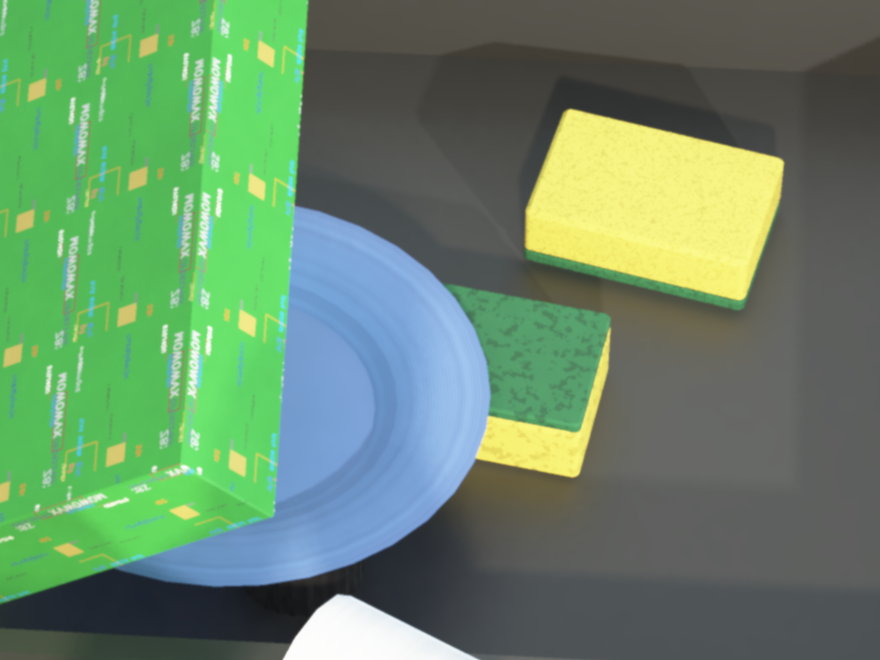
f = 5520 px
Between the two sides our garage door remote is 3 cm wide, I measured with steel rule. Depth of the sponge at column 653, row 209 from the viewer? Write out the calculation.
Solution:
True size ≈ 6.8 cm
Edge pixels: (634, 284), (670, 133)
Size in pixels = √((670 − 634)² + (284 − 133)²) = 155 px
Distance from the camera = focal length × true size ÷ size in pixels = 5520 × 6.8 ÷ 155 = 242.2 cm
